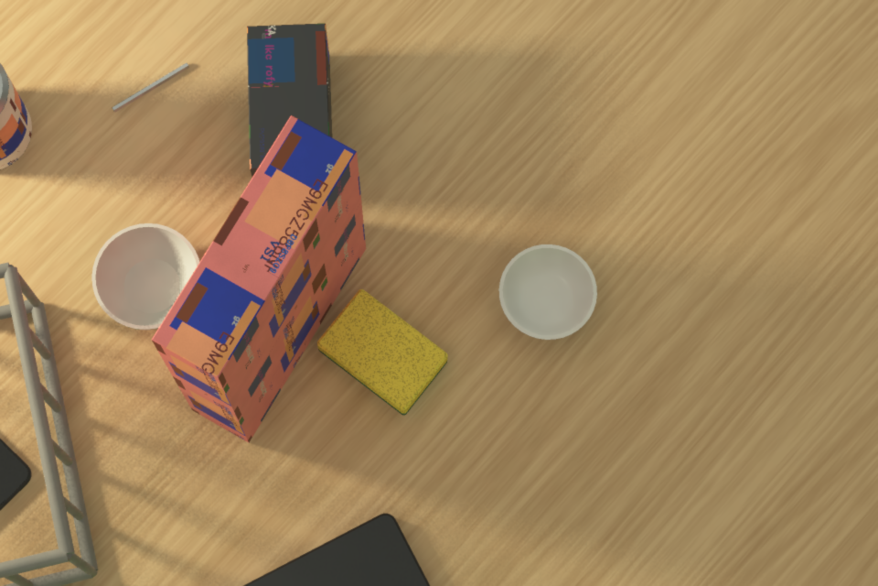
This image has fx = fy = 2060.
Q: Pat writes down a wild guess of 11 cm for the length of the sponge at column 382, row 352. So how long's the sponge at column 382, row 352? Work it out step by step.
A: Depth: about 167.3 cm
Edges: (337, 317), (427, 386)
Apparent size = sqrt((427 - 337)^2 + (386 - 317)^2) = 113 px
Actual size = depth * apparent size / focal length = 167.3 * 113 / 2060 = 9.2 cm
